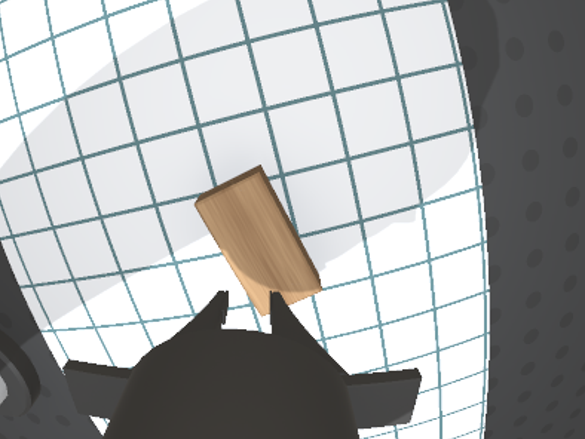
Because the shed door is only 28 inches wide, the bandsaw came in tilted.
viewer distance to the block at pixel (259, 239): 8.1 inches
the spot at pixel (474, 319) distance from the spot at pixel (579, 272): 3.7 inches
